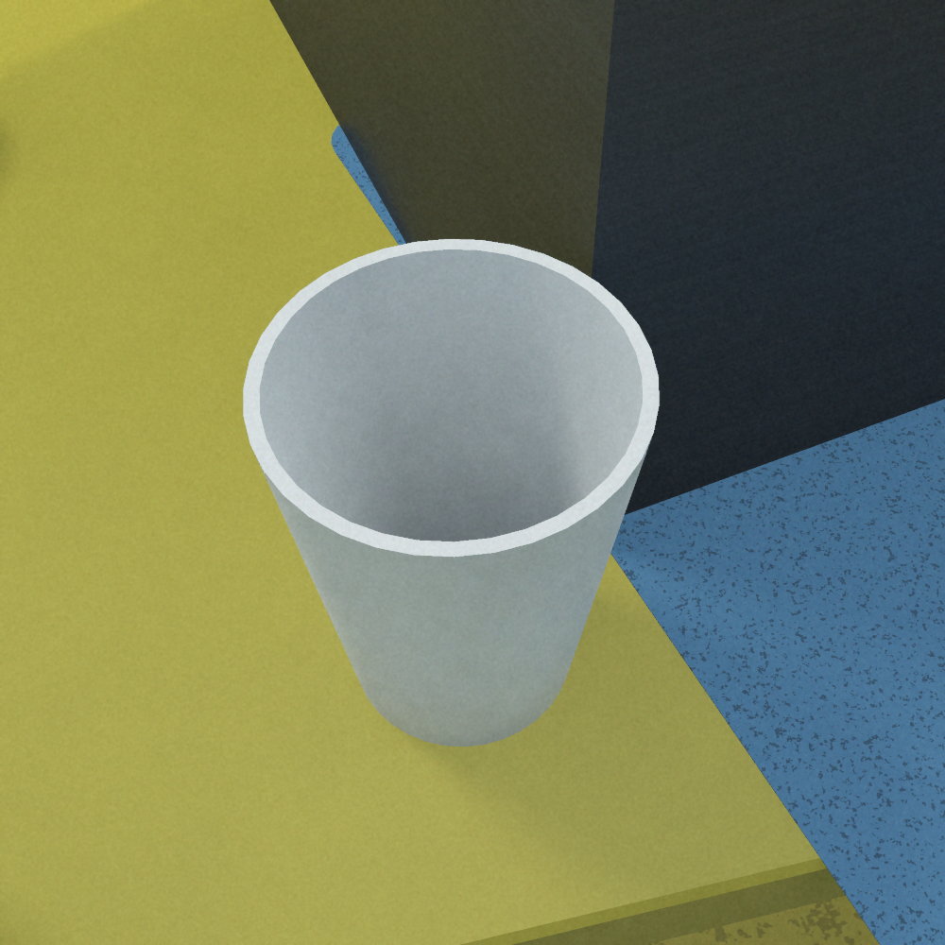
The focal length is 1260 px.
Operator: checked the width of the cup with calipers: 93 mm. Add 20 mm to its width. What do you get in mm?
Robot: 113 mm
